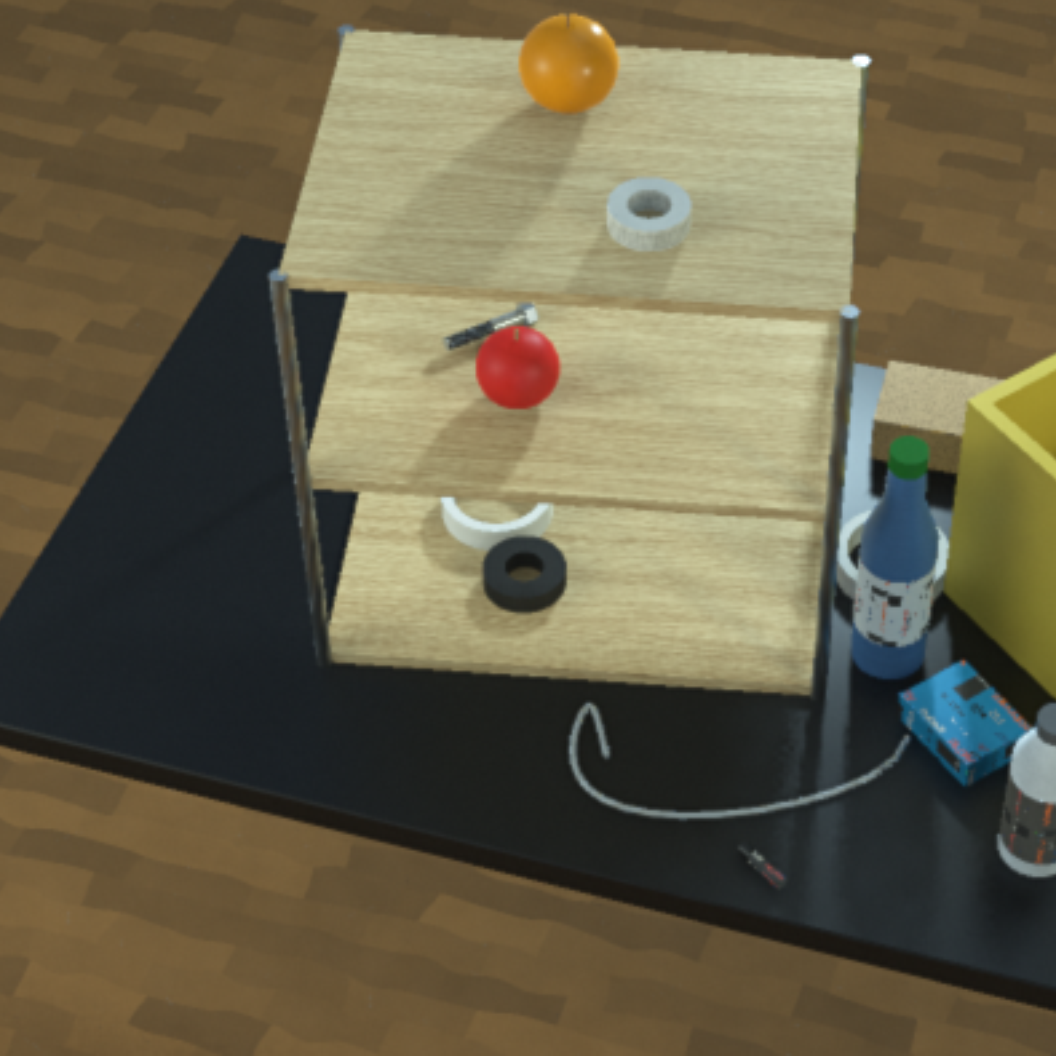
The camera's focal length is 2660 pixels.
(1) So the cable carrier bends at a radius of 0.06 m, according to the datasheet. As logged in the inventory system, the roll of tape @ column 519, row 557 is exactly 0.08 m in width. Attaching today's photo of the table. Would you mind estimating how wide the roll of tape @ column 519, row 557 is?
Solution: Using the given value, 0.08 m.
